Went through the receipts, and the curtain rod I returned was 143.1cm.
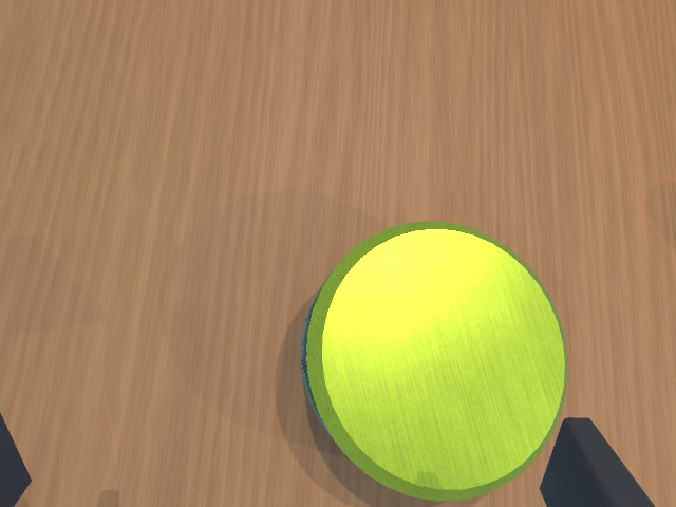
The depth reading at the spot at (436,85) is 19.8cm.
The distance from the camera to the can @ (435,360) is 13.4cm.
